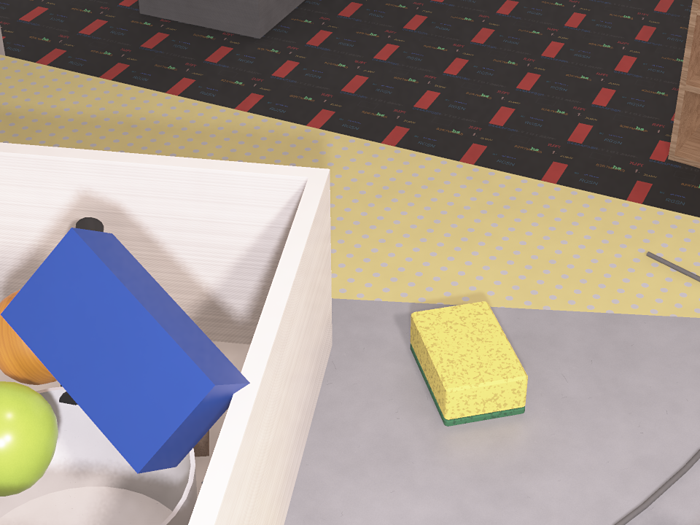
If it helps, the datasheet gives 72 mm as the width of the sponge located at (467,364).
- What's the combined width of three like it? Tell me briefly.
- It works out to 216 mm.
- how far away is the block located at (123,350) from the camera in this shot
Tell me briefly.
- 795 mm.
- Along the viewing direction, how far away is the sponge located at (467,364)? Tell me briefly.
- 1035 mm.
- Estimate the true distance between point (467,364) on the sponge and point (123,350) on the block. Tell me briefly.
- I get 328 mm.
